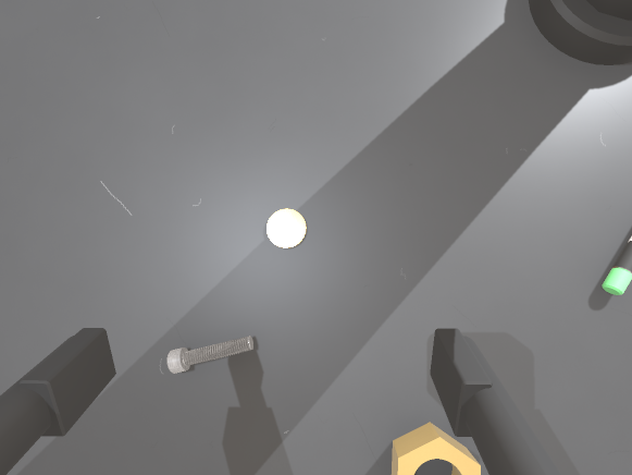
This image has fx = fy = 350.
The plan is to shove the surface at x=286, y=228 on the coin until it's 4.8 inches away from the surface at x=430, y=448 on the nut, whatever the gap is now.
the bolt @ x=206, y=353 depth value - 7.5 inches
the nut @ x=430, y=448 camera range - 6.5 inches
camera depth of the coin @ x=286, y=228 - 8.1 inches
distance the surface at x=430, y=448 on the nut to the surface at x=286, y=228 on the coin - 5.3 inches
